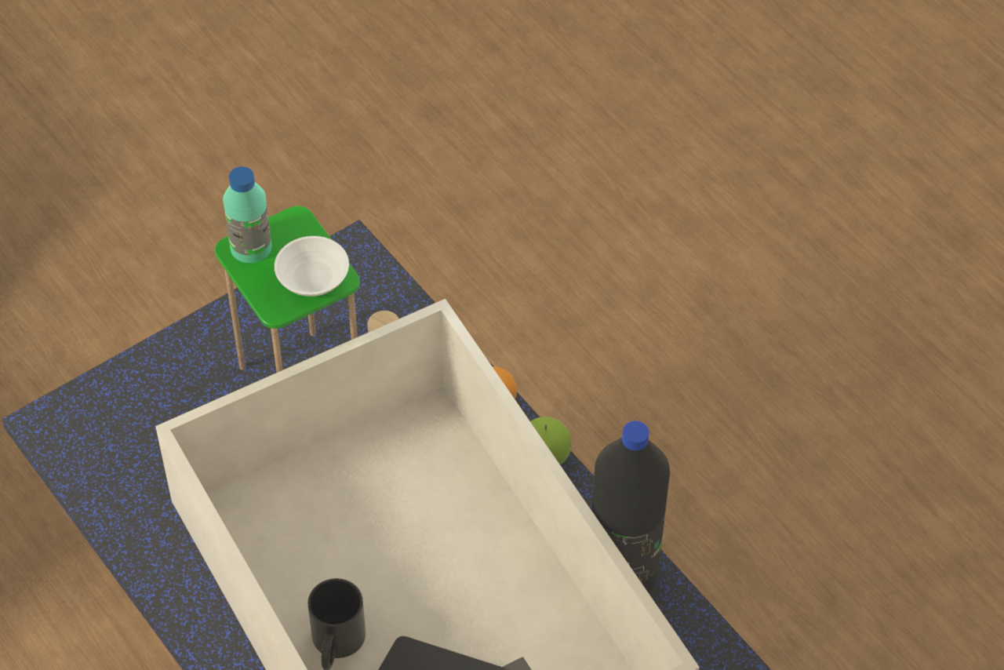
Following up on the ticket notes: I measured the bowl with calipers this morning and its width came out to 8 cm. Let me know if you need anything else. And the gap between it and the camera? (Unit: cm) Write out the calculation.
True size ≈ 8.0 cm (as stated)
Opposite edges: (274, 266), (348, 266)
Size in the image = 348 - 274 = 74 px
Focal length ≈ 2220 px
Distance = focal length * true size / size in the image = 2220 * 8.0 / 74 = 240.0 cm
